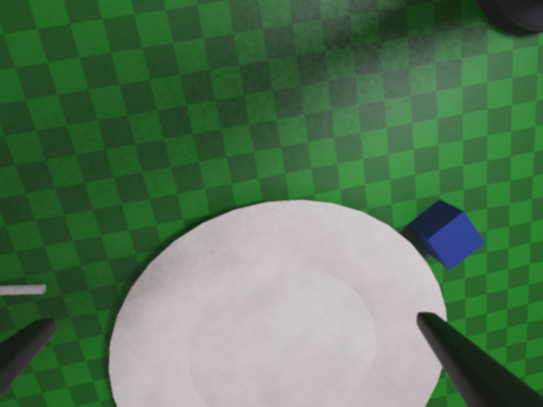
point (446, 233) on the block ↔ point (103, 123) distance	245 mm
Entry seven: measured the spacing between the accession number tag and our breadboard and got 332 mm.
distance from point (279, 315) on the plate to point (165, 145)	155 mm
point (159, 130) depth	269 mm
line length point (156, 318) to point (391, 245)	181 mm
